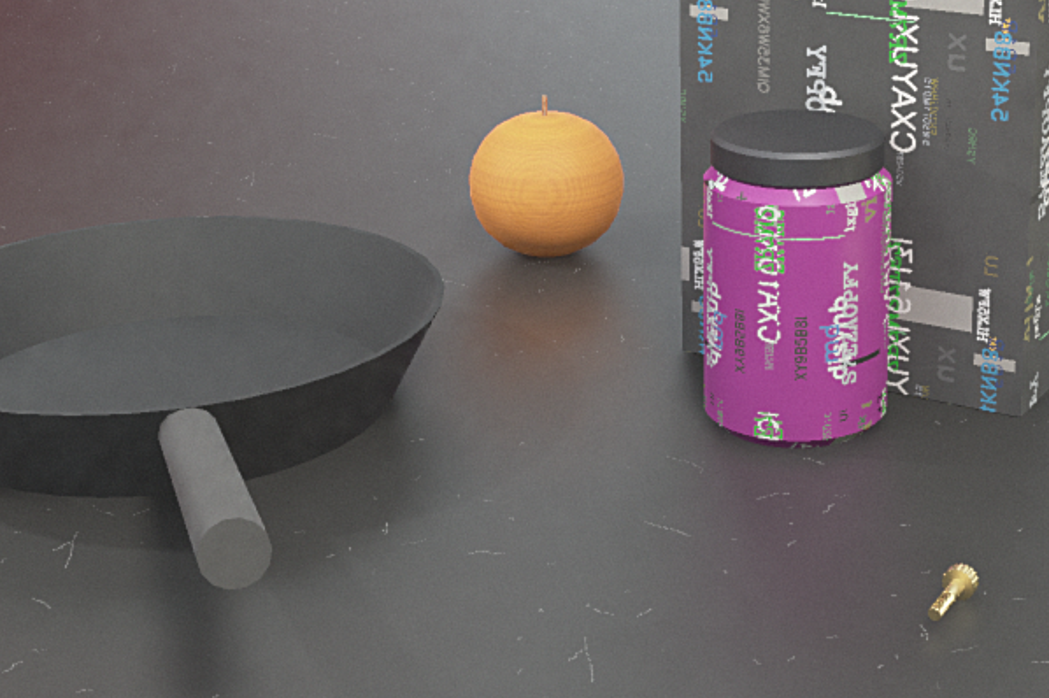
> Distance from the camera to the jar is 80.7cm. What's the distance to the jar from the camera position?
80.7cm
